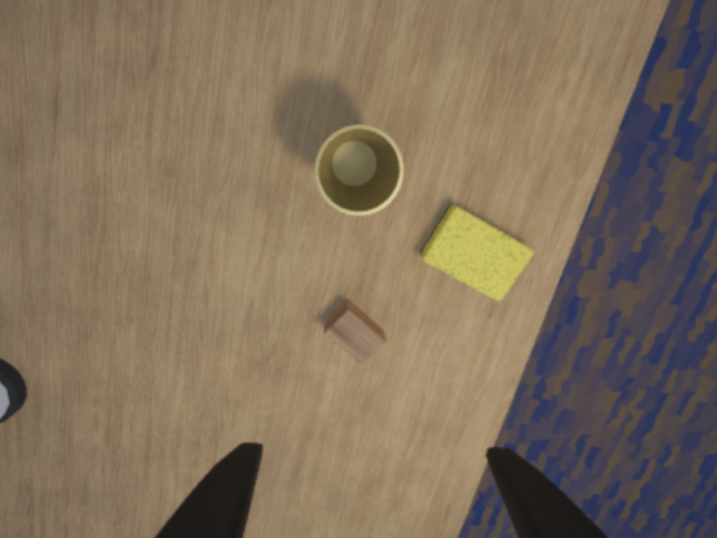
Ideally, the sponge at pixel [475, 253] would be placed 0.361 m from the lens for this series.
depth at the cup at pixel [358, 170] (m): 0.447
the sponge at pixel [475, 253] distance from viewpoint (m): 0.461
